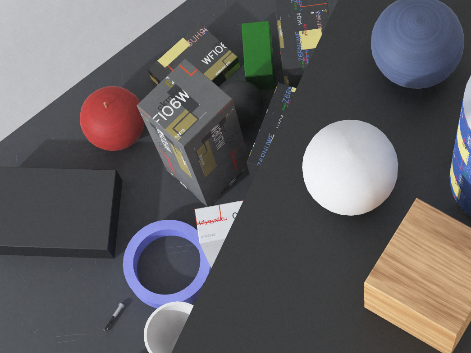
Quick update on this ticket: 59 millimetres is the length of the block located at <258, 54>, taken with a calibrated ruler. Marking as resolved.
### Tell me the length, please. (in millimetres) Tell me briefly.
Using the given value, 59 millimetres.

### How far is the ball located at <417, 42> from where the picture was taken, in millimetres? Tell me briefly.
The depth is 528 millimetres.

